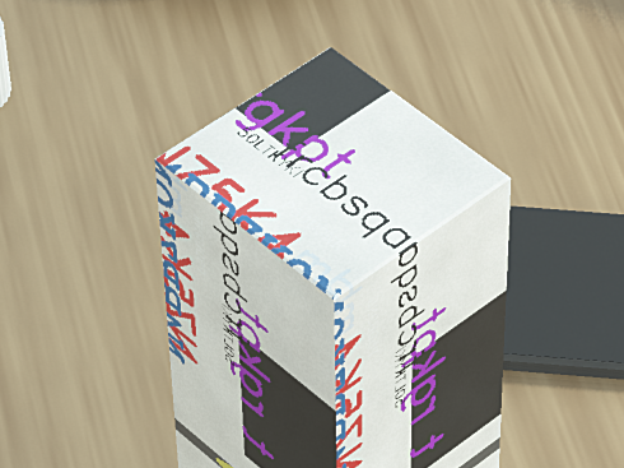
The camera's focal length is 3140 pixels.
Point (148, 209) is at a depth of 1.166 m.
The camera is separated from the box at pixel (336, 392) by 0.866 m.
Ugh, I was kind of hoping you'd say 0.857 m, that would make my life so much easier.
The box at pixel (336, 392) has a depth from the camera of 0.866 m.
